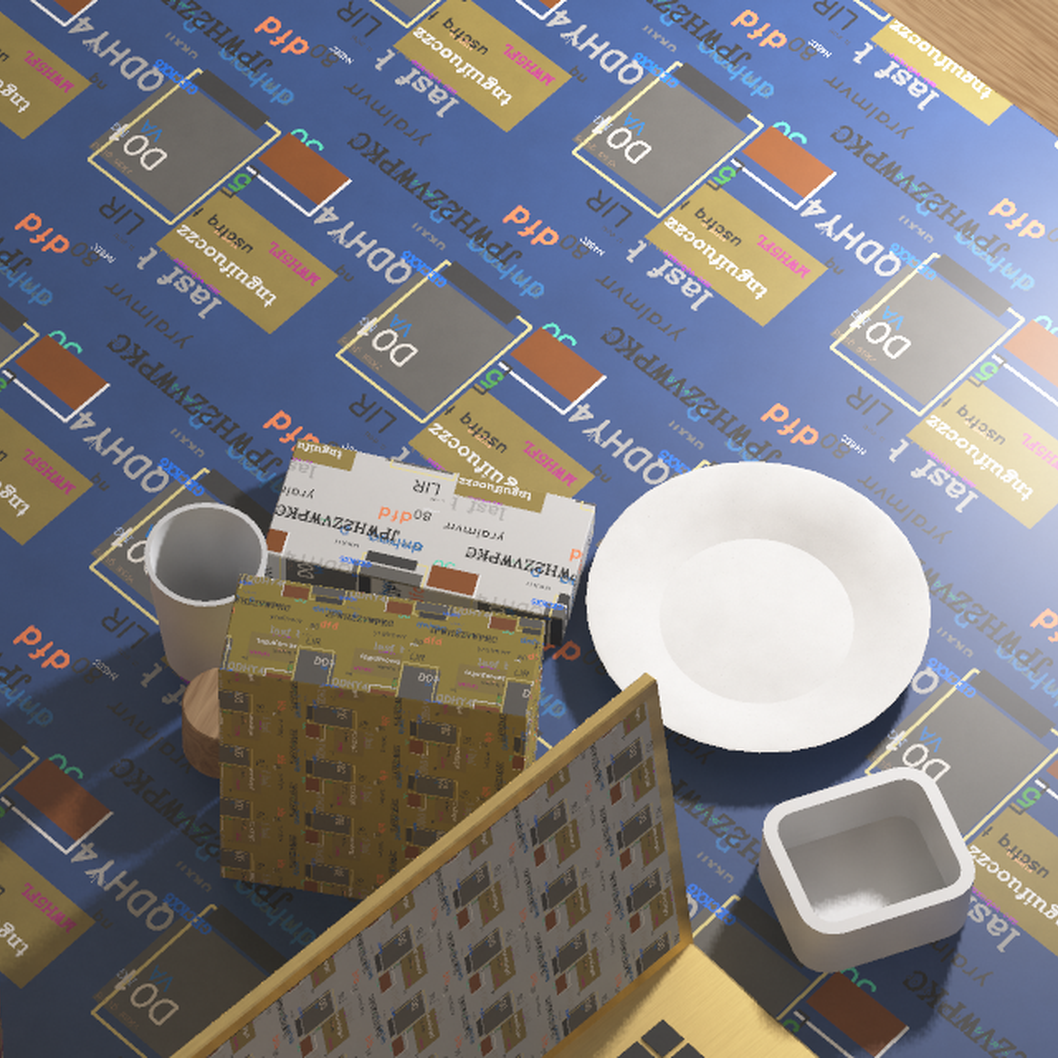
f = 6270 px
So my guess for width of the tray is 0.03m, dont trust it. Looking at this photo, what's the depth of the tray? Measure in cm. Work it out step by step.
Real size ≈ 10.5 cm
Opposite edges: (770, 899), (961, 839)
Size in the image = √((961 − 770)² + (899 − 839)²) = 200 px
Depth = focal length × real size / size in the image = 6270 × 10.5 / 200 = 329.2 cm
